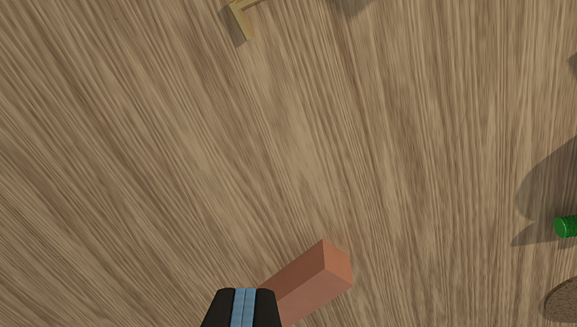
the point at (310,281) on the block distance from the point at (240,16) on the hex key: 0.246m
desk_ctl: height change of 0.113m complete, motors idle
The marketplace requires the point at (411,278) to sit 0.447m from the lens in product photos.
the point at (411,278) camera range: 0.431m
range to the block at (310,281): 0.376m
